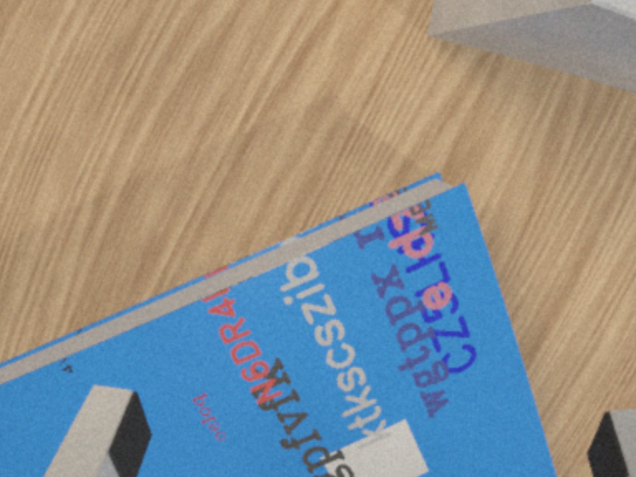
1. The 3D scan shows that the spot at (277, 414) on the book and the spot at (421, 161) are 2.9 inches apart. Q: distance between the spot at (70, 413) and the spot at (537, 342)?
5.2 inches.
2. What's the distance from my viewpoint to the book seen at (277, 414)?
5.7 inches.
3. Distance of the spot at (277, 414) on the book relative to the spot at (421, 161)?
2.9 inches.
